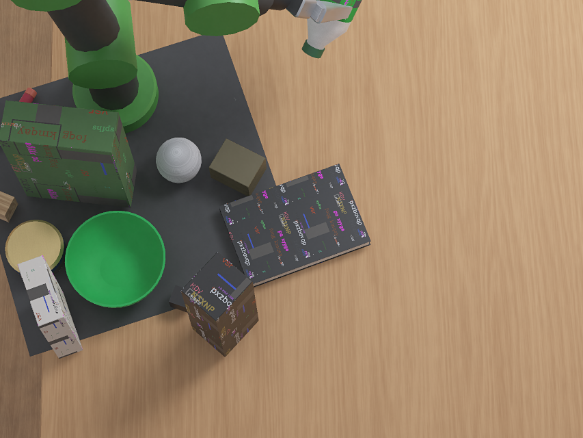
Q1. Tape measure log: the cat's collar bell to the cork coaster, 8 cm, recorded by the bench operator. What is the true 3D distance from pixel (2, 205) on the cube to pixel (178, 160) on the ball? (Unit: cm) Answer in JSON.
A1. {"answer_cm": 27}

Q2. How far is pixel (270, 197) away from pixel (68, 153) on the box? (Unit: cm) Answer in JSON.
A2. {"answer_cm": 33}

